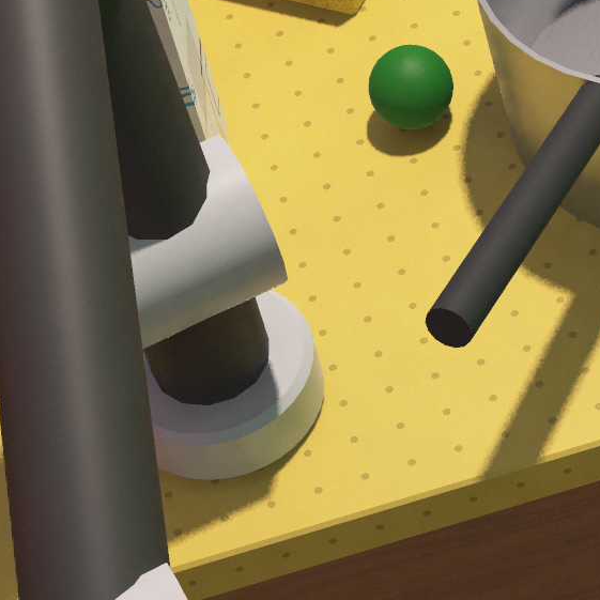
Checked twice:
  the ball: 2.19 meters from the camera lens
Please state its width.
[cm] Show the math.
Depth = 219.0 cm (your figure)
Opposite edges: (369, 87), (452, 87)
Span in pixels = 452 − 369 = 83 px
Focal length ≈ 3280 px
True span = depth × span in pixels ÷ focal length = 219.0 × 83 ÷ 3280 = 5.5 cm
